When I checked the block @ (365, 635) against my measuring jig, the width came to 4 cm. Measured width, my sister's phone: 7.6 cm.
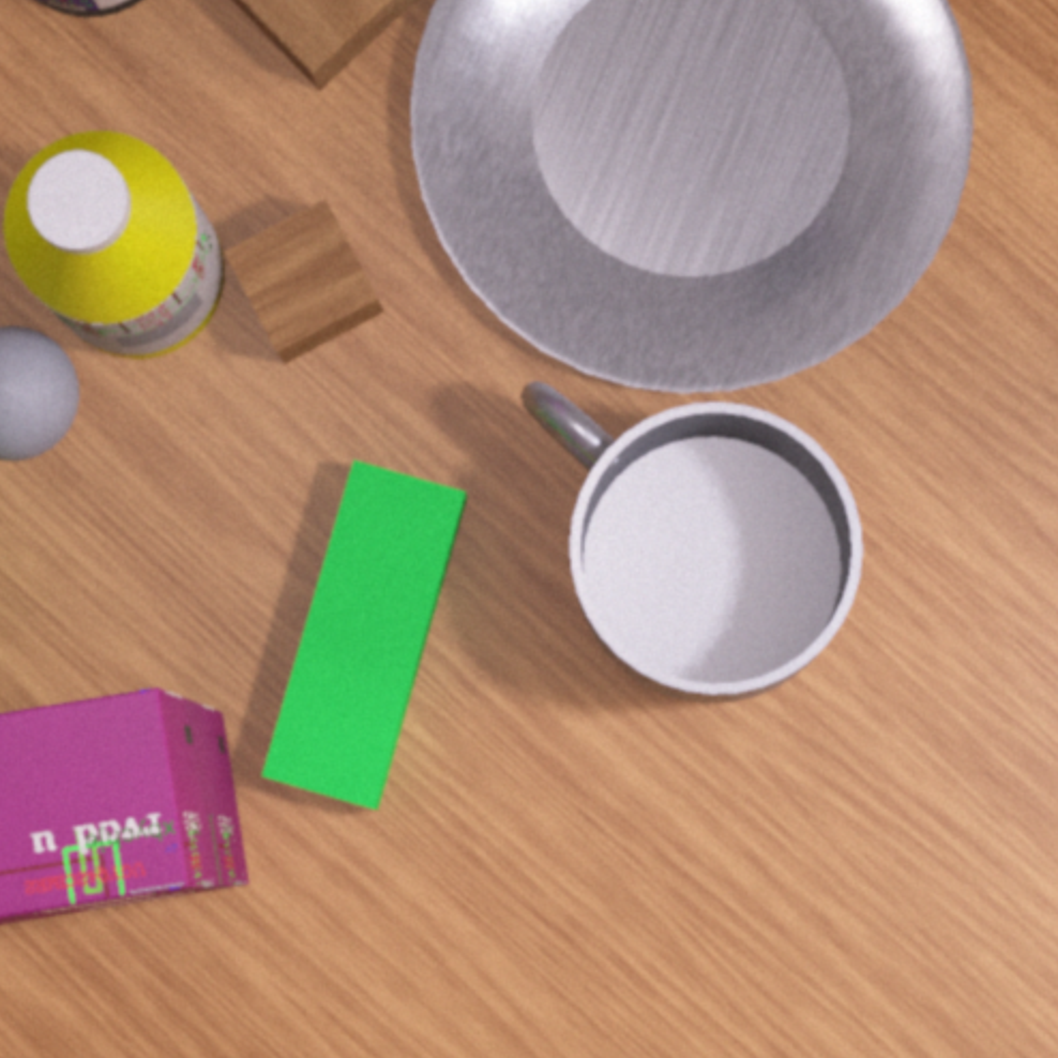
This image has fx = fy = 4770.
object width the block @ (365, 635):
4 cm
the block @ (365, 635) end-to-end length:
11 cm
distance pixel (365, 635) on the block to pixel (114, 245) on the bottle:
19 cm
